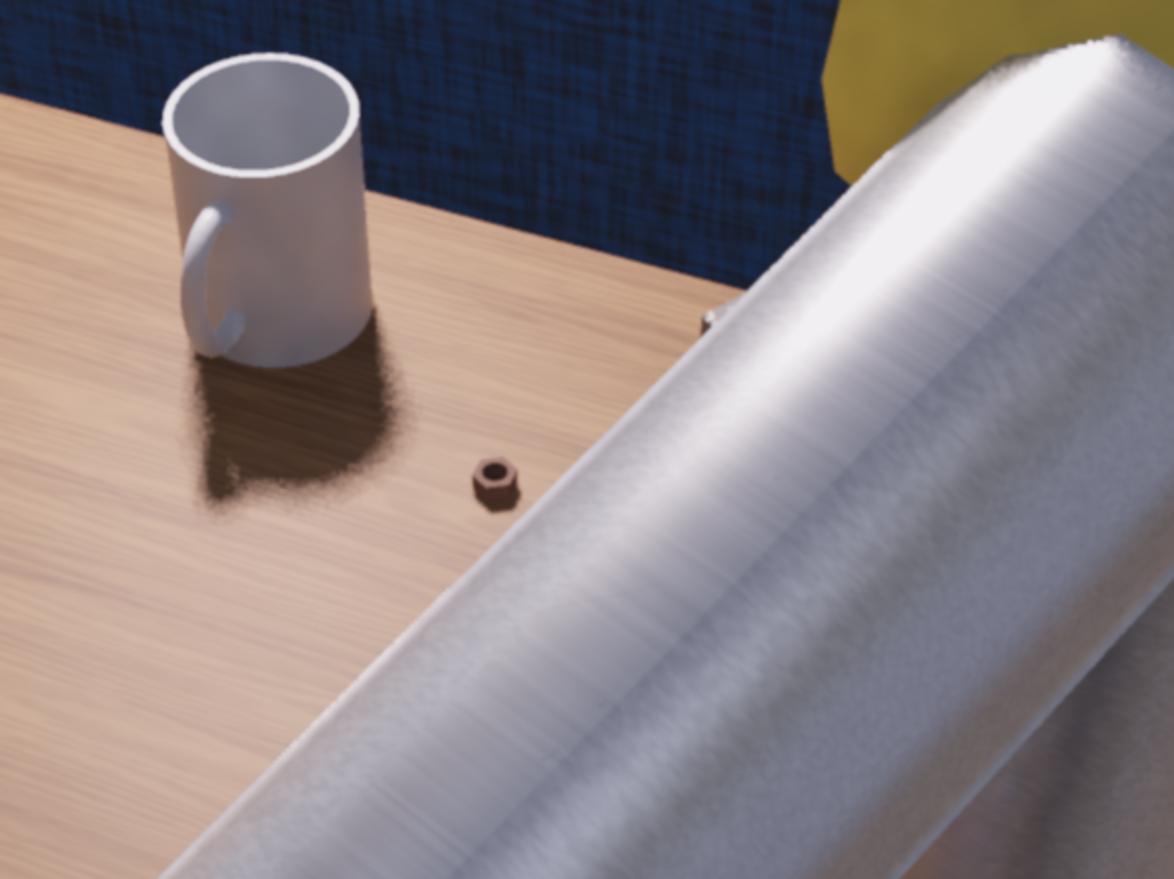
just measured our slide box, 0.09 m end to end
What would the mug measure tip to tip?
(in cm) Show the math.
Depth: about 125.7 cm
Opposite edges: (256, 57), (281, 364)
Size in the image = sqrt((281 - 256)^2 + (364 - 57)^2) = 308 px
Focal length: about 3050 px
Real size = depth * size in the image / focal length = 125.7 * 308 / 3050 = 12.7 cm
